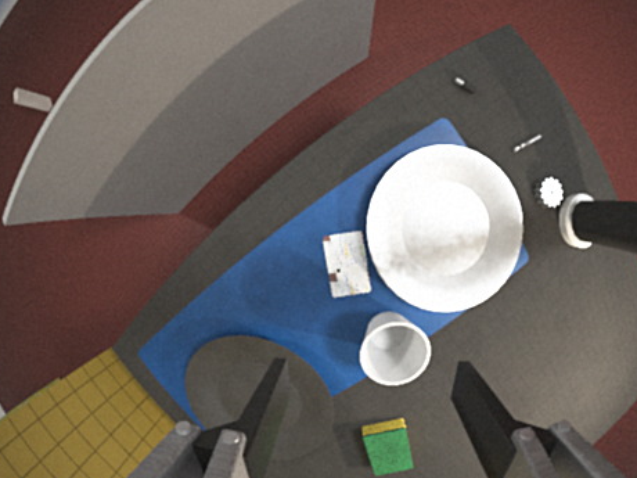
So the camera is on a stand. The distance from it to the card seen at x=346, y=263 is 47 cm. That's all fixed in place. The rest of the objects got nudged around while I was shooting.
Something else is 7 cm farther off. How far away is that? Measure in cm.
54 cm
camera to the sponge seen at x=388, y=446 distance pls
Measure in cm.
45.7 cm
